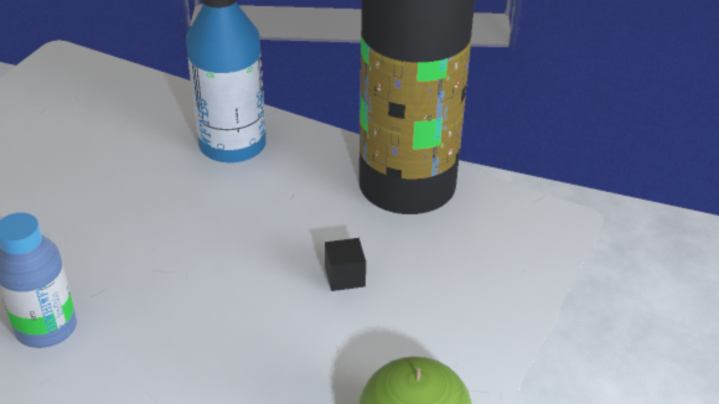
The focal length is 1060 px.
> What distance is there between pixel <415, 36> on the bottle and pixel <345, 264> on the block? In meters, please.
0.184 m.
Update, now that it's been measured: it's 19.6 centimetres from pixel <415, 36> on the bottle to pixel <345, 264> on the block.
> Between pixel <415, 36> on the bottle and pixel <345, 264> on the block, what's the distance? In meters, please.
0.196 m.
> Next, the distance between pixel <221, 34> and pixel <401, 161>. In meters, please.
0.197 m.
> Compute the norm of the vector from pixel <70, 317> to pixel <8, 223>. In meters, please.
0.099 m.
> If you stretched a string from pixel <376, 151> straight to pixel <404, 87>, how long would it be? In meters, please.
0.081 m.
